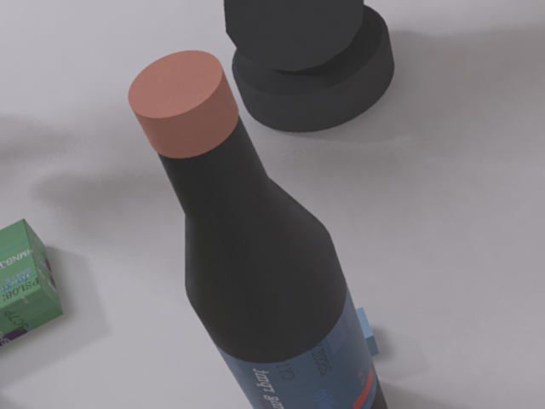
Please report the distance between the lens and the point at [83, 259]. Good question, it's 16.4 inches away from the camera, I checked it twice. 16.4 inches.
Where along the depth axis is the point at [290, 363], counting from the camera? 9.4 inches.
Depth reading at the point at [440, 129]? 16.1 inches.
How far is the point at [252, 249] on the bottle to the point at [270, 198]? 0.6 inches.
